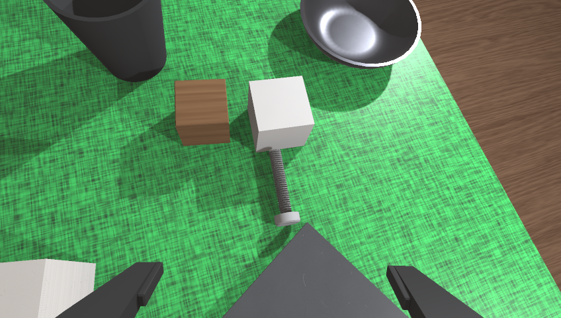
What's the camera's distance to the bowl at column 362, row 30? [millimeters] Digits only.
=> 319
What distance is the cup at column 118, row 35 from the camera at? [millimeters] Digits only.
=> 211
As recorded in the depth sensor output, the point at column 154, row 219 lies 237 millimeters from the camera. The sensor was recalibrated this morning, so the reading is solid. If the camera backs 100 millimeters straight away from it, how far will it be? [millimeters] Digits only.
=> 337
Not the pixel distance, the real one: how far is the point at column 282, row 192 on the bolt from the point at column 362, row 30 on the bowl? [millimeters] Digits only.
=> 190
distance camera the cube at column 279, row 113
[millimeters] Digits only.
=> 233
